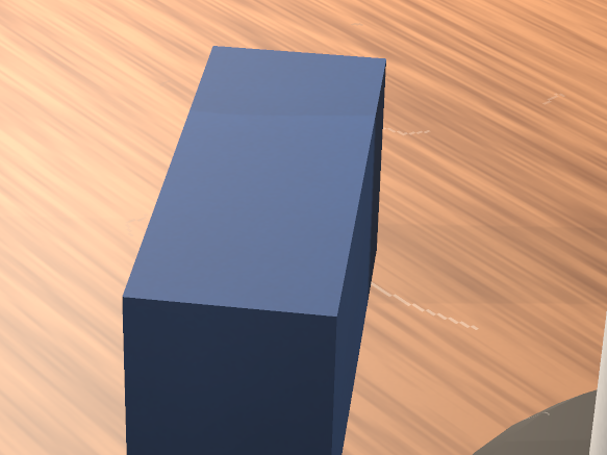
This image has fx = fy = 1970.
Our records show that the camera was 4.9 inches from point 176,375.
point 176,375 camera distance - 4.9 inches
